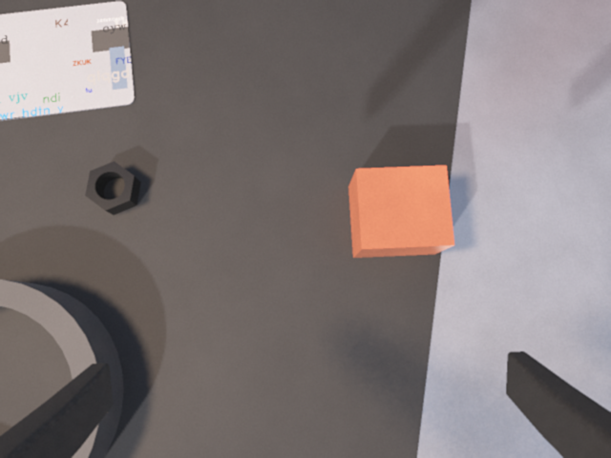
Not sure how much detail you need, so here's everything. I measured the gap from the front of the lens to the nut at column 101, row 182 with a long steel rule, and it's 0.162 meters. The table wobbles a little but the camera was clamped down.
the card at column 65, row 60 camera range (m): 0.173
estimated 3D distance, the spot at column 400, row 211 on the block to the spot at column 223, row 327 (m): 0.068
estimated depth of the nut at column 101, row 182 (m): 0.162
